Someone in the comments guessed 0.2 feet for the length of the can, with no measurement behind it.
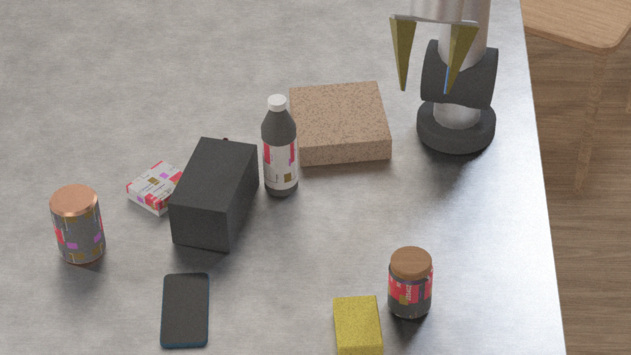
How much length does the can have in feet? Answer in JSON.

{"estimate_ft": 0.4}

